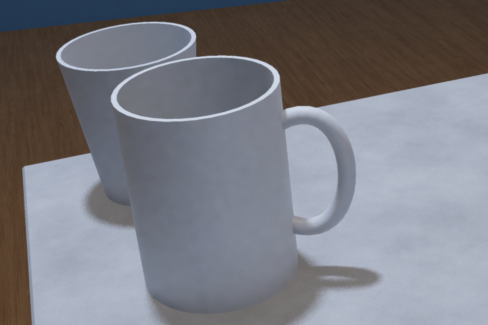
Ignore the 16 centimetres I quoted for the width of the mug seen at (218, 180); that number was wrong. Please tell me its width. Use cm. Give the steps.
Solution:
Distance from the camera: about 50.4 cm
Opposite edges: (129, 200), (354, 157)
Apparent size = sqrt((354 - 129)^2 + (200 - 157)^2) = 229 px
Focal length: about 940 px
Real size = distance from the camera * apparent size / focal length = 50.4 * 229 / 940 = 12.3 cm
